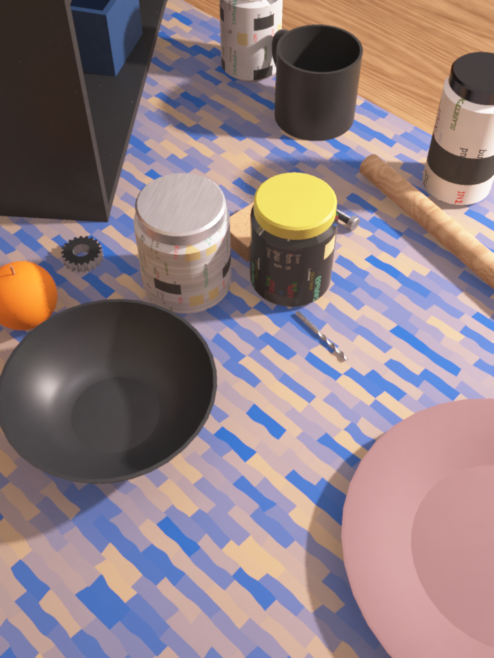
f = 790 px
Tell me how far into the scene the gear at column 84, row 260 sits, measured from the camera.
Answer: 74.2 cm
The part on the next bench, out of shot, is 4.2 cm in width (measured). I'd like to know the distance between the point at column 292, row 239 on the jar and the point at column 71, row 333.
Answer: 20.2 cm
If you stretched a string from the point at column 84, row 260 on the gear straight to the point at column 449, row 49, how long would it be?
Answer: 171.8 cm
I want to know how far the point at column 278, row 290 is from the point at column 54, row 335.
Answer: 19.7 cm
